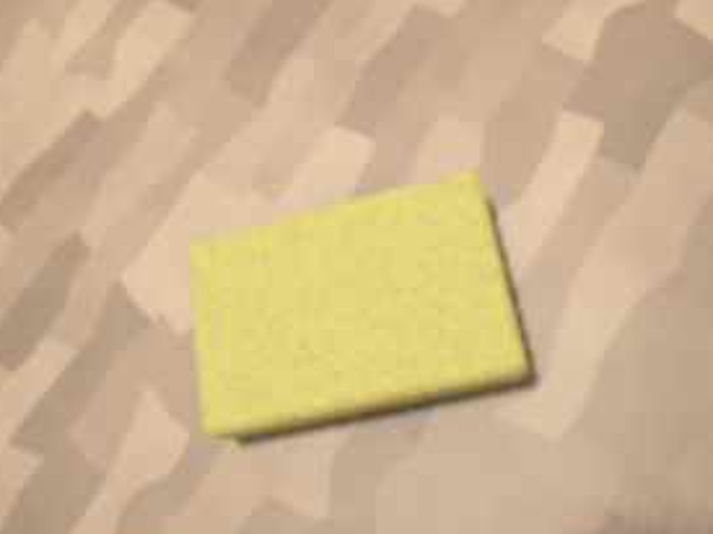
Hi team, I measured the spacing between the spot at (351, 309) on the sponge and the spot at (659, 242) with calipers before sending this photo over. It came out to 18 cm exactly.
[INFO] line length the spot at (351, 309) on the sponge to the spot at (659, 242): 18 cm.
